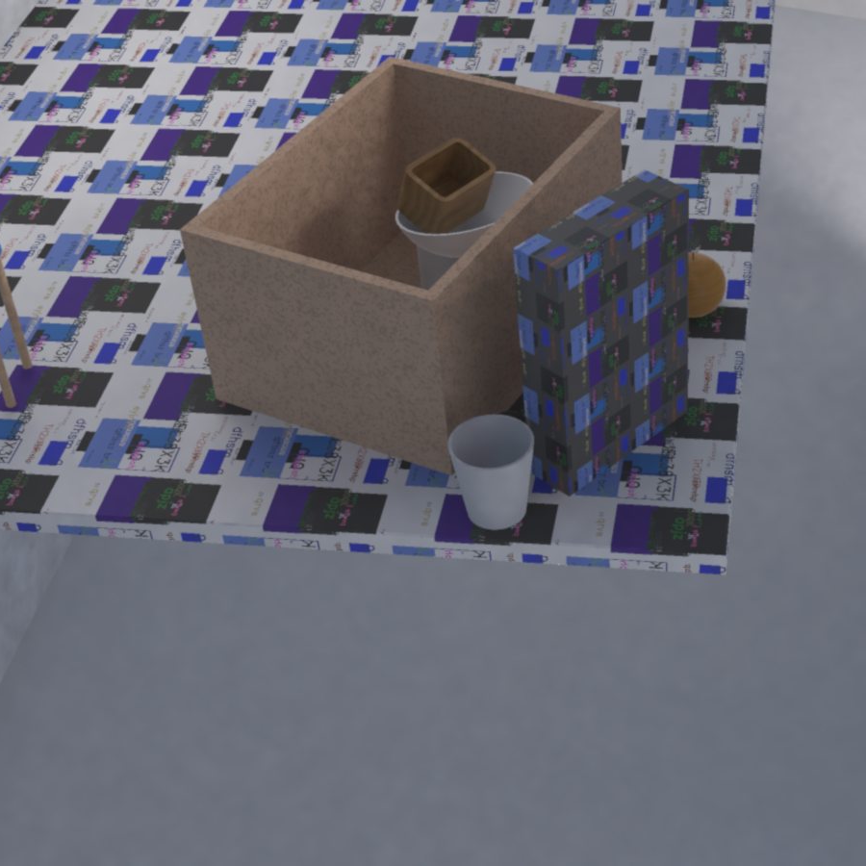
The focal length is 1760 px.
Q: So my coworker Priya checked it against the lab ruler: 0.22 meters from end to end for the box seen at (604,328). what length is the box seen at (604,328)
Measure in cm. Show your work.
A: Actual size ~ 22.0 cm (your figure)
No estimate is needed, so the answer is 22.0 cm.
